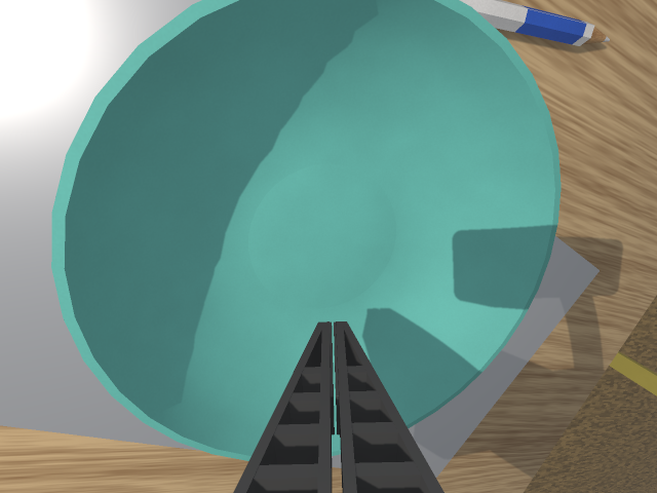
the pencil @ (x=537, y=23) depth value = 143mm
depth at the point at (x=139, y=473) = 185mm
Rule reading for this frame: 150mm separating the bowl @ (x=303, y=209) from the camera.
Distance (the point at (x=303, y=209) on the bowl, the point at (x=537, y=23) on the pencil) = 142mm
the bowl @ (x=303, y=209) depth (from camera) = 150mm
